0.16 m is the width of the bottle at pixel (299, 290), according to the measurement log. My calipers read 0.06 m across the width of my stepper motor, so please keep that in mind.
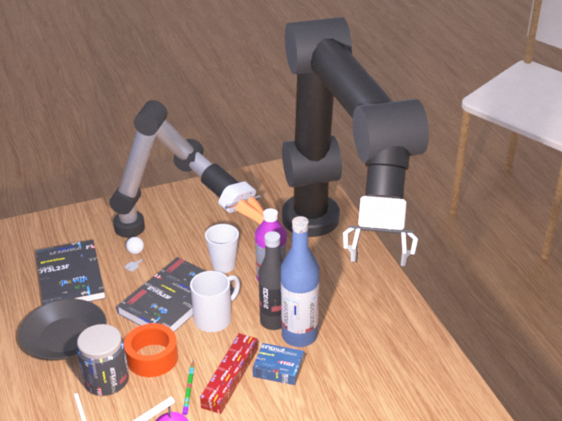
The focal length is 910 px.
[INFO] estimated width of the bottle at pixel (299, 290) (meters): 0.16
